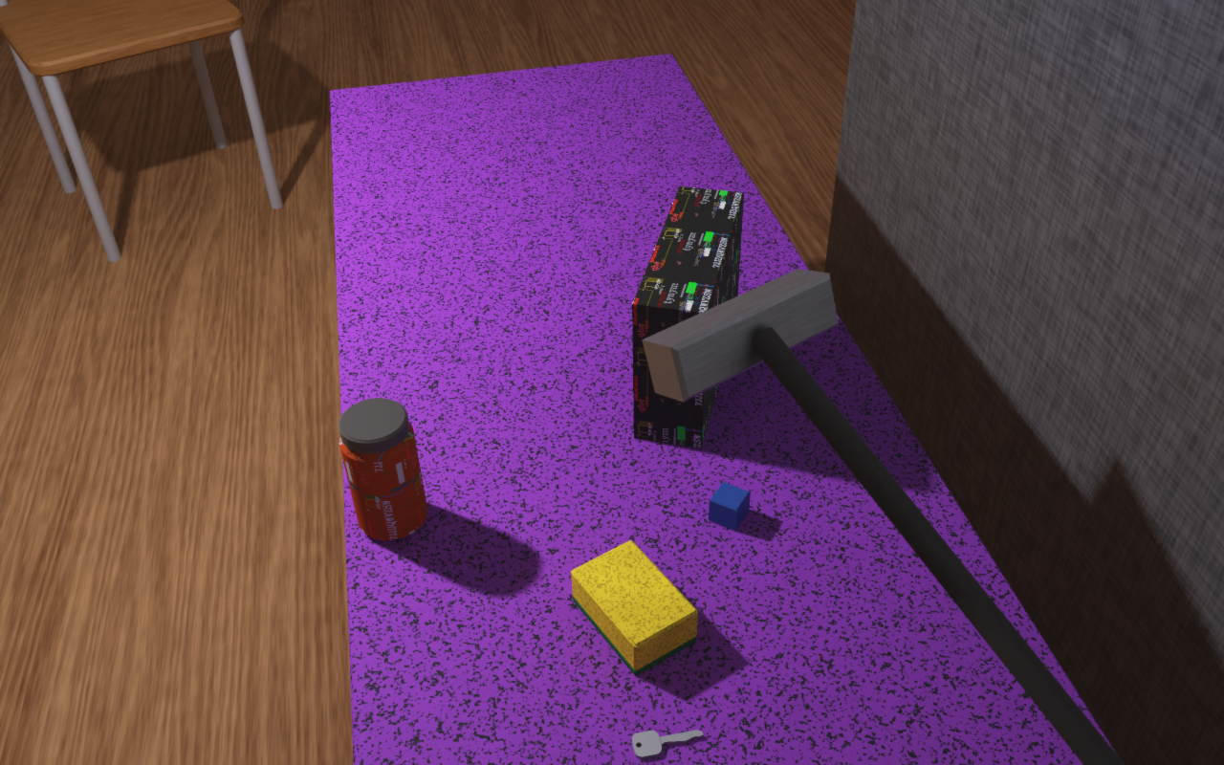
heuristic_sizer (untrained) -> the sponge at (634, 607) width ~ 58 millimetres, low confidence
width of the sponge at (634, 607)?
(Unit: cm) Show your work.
Distance ≈ 86.2 cm
Endpoints: (600, 633), (667, 578)
Size in the image = √((667 - 600)² + (633 - 578)²) = 87 px
Focal length ≈ 1120 px
Actual size = distance · size in the image / focal length = 86.2 · 87 / 1120 = 6.7 cm
